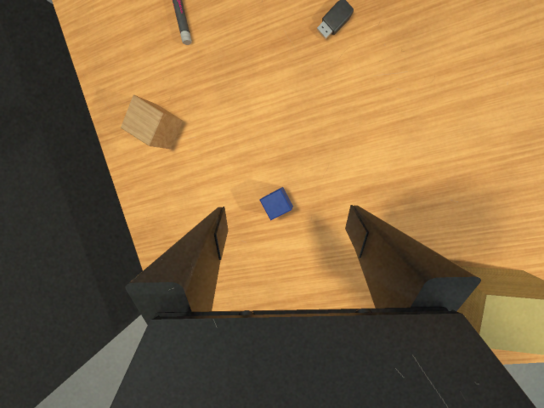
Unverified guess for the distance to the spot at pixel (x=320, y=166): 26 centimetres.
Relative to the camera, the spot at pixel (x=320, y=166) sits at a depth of 25 centimetres.
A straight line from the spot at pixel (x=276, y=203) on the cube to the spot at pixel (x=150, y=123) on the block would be 17 centimetres long.
